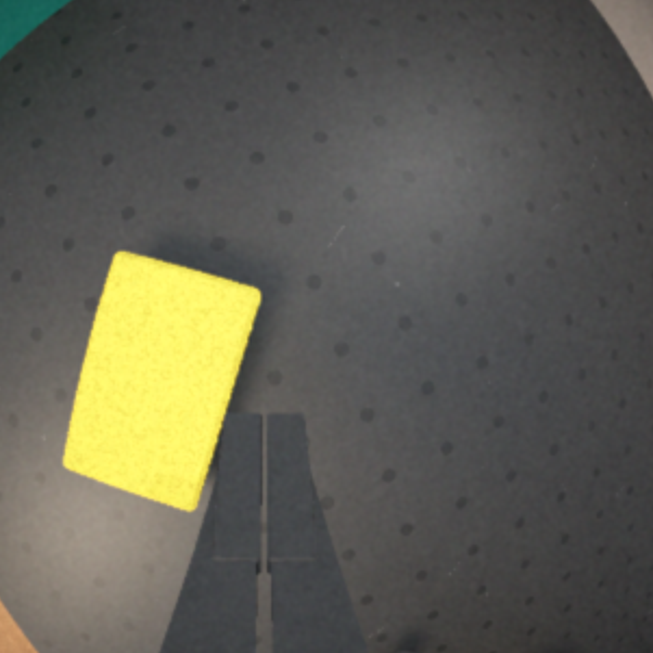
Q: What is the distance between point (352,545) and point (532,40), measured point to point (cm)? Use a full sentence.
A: The vector from point (352,545) to point (532,40) has a length of 31 cm.
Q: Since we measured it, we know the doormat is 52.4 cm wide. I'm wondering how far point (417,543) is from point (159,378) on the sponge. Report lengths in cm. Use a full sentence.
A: Point (159,378) on the sponge and point (417,543) are 14 cm apart.
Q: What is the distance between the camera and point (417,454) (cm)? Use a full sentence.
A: The depth of point (417,454) is 17.6 cm.
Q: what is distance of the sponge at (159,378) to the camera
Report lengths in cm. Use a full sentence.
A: Relative to the camera, the sponge at (159,378) sits at a depth of 13.4 cm.
